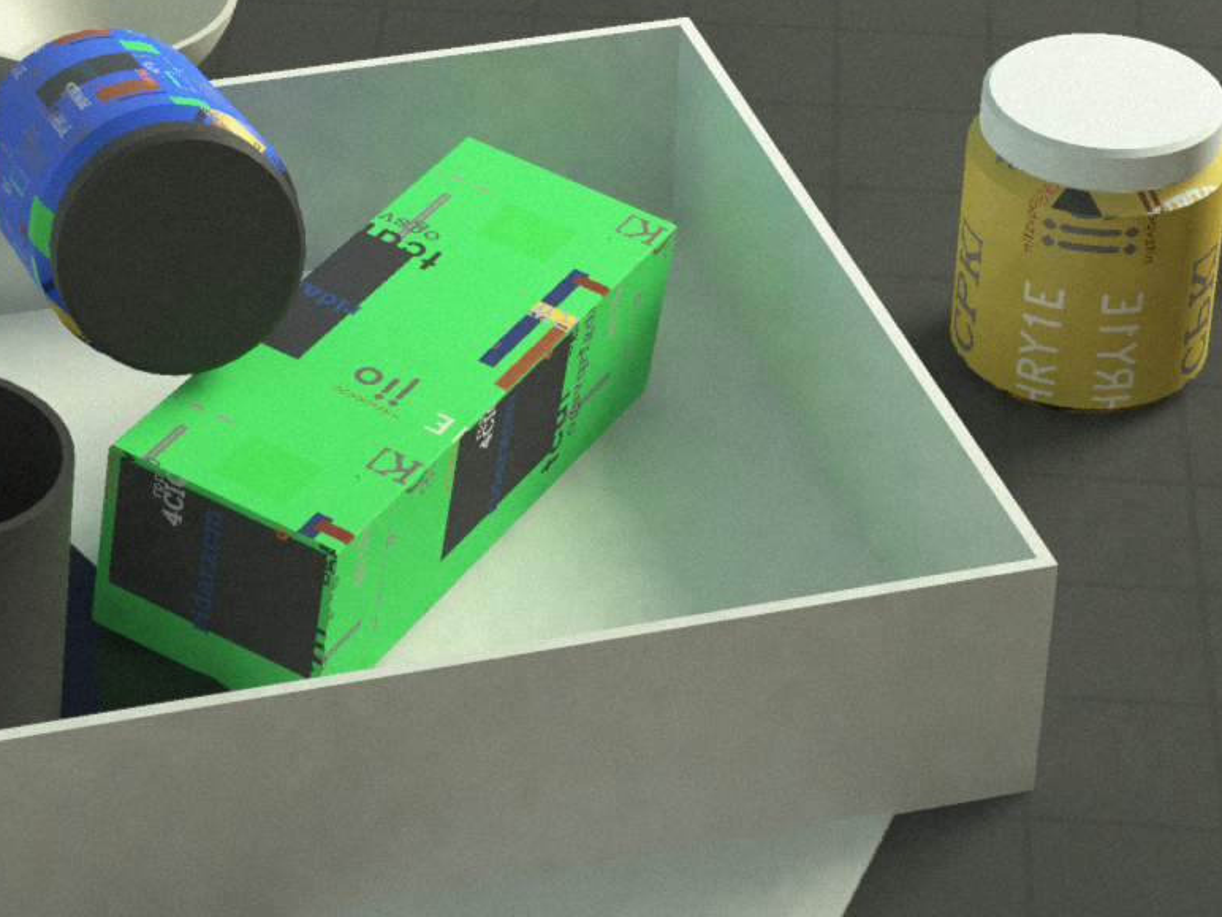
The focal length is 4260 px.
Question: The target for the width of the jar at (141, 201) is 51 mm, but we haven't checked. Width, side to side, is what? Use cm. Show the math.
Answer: Depth ≈ 116.5 cm
Endpoints: (30, 275), (252, 127)
Span in the image = √((252 − 30)² + (275 − 127)²) = 267 px
Real span = depth × span in the image ÷ focal length = 116.5 × 267 ÷ 4260 = 7.3 cm
